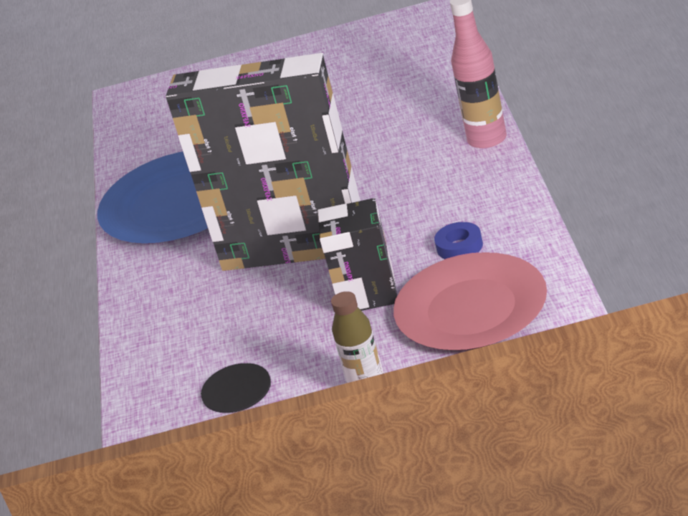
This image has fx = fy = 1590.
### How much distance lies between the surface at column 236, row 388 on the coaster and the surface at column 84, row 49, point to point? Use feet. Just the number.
8.4

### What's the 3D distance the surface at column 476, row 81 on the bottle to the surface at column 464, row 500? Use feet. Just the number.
2.8

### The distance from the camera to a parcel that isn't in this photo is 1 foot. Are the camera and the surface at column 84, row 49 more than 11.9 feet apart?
yes

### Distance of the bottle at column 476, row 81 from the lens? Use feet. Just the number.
7.5

